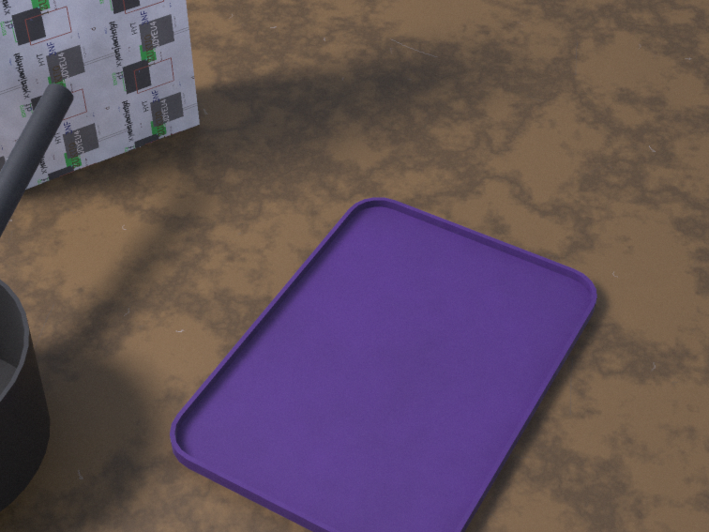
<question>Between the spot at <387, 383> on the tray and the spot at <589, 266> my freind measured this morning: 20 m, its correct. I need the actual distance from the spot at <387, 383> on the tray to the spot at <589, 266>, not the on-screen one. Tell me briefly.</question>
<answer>20 m can't be right. It looks like about 19.8 centimeters.</answer>
